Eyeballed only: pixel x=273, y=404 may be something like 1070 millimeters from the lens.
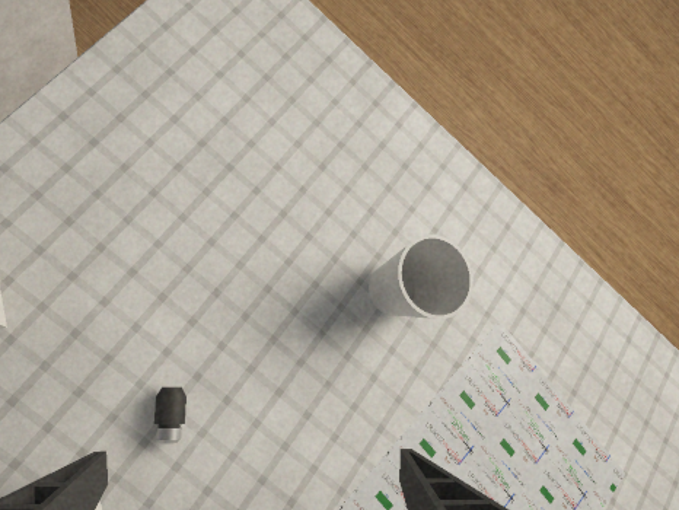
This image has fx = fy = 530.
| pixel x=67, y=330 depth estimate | 391 millimeters |
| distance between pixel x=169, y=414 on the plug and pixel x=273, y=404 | 90 millimeters |
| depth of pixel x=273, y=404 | 440 millimeters |
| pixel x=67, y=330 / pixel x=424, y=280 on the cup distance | 308 millimeters |
